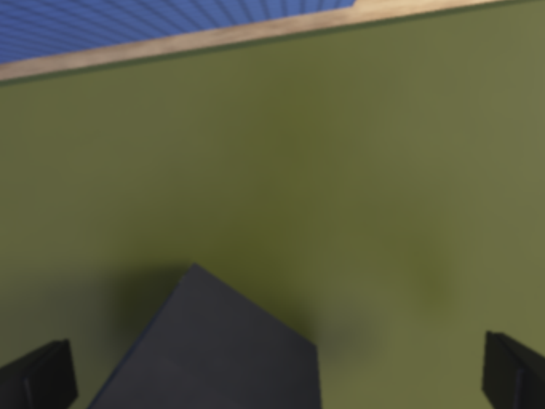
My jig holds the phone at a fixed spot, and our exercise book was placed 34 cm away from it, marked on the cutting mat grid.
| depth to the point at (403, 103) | 11 cm |
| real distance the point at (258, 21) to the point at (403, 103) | 90 cm |
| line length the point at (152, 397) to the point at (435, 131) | 9 cm |
